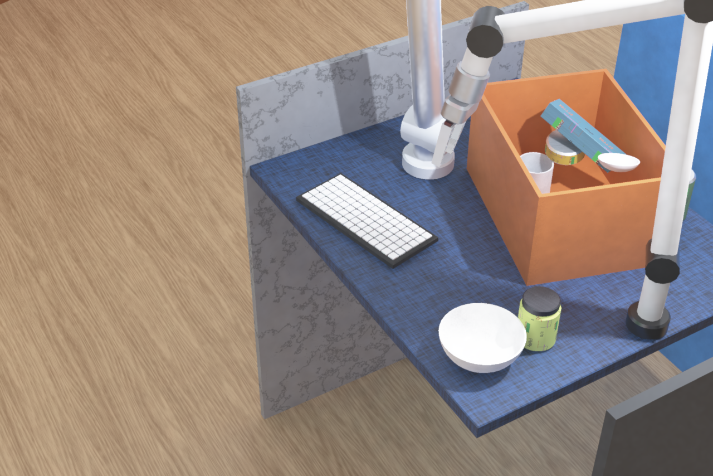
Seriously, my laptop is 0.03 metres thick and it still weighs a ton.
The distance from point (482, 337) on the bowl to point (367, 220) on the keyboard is 0.39 metres.
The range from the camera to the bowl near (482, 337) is 2.04 metres.
